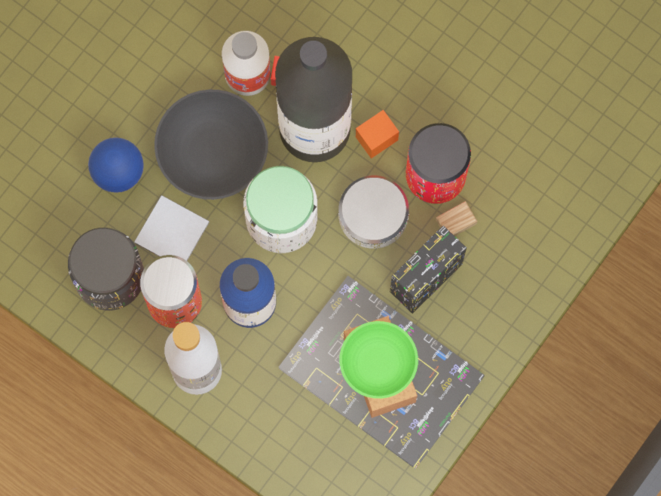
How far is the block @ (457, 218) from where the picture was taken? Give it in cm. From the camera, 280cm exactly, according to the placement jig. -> It's 280cm away.
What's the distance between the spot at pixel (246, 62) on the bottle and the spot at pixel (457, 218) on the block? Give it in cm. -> 30cm
